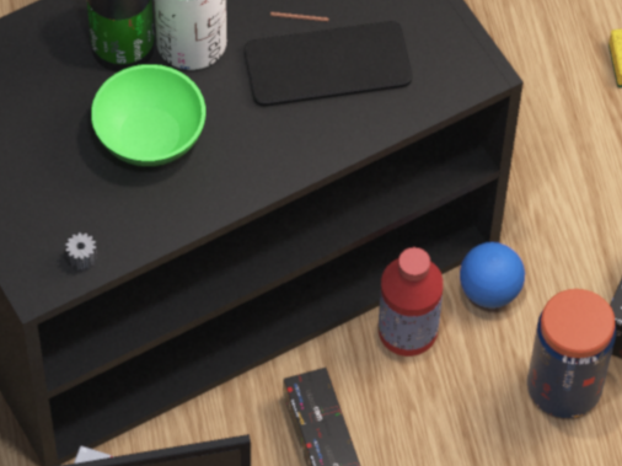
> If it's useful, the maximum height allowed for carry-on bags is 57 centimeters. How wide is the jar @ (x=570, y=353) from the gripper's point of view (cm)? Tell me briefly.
Something like 7 centimeters.
